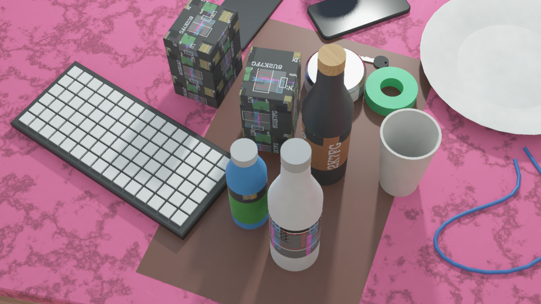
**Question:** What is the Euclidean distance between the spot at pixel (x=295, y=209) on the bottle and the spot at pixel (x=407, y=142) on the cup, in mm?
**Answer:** 229 millimetres

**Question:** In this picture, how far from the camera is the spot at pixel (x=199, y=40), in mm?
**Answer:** 920 millimetres

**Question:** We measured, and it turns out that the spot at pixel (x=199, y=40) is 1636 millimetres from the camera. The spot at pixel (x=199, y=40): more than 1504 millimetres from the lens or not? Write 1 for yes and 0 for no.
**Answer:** 1

